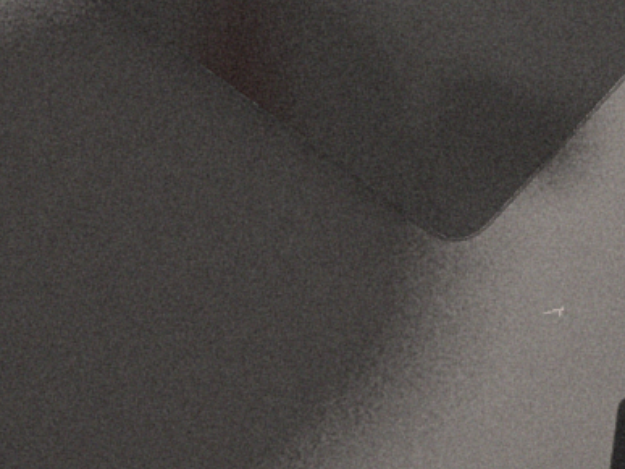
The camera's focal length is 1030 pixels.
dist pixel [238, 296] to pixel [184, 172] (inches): 1.4
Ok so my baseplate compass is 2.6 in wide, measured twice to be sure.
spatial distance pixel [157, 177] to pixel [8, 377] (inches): 2.7
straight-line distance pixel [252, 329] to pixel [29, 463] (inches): 2.9
